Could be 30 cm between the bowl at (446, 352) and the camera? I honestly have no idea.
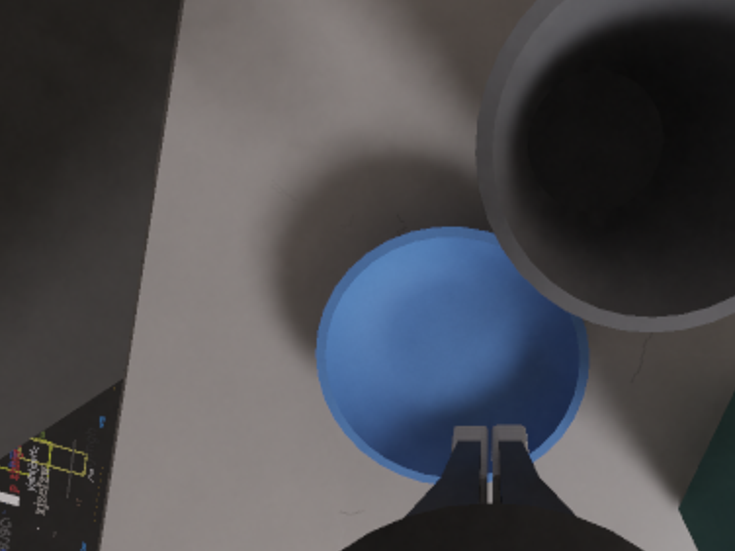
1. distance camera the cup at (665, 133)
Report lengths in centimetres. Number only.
19.1
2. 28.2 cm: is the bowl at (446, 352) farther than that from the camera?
No
